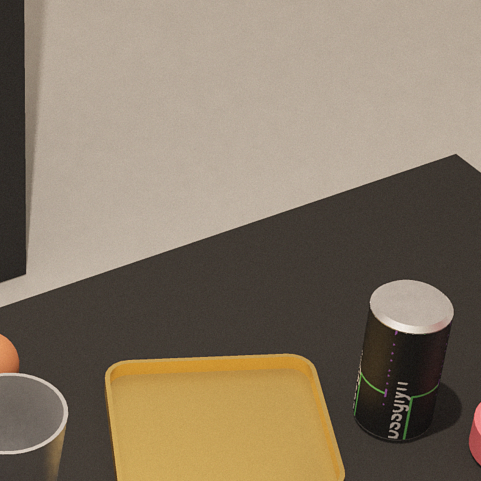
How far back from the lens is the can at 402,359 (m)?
1.24 m
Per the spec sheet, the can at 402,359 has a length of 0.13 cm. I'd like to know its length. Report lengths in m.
I think there's been a mix-up: it looks like 0.13 m, not 0.13 cm.
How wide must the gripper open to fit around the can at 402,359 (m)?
0.06 m
